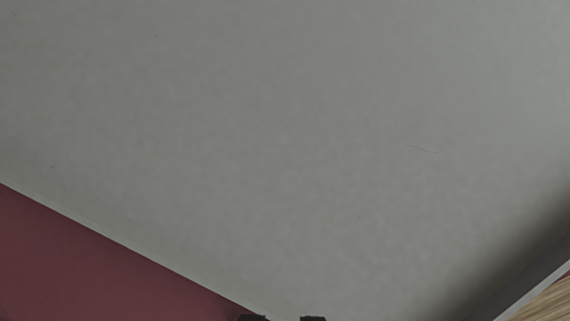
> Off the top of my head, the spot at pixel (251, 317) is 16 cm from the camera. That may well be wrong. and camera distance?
11.9 cm
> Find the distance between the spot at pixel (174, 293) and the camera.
19.4 cm
